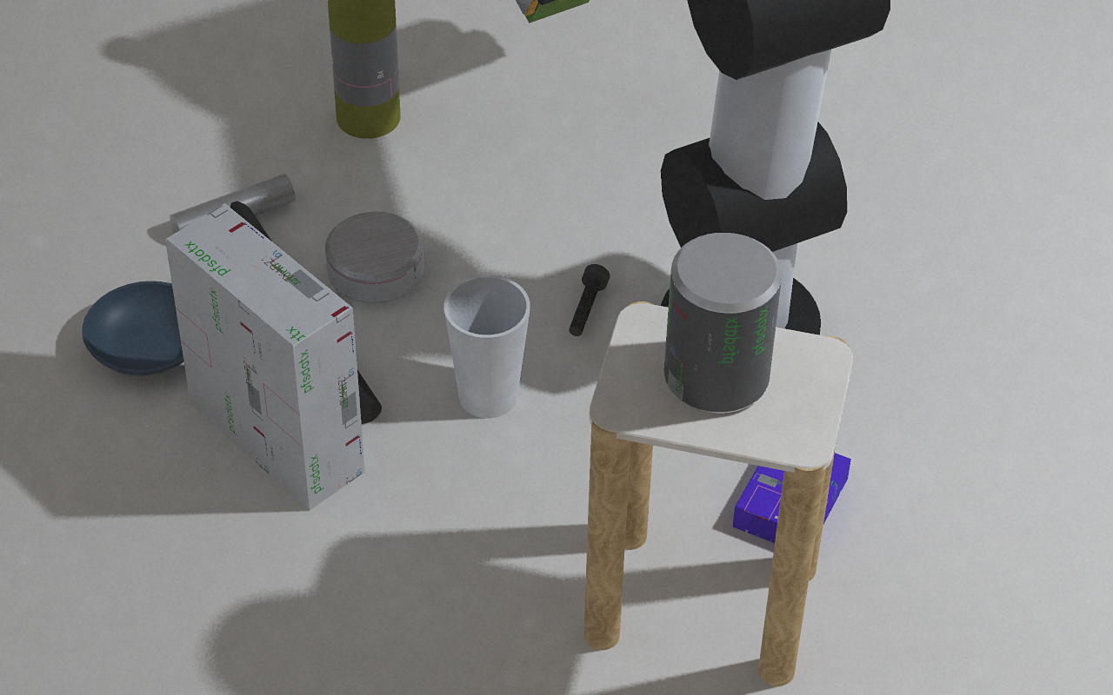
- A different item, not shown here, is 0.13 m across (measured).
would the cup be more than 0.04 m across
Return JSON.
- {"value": true}
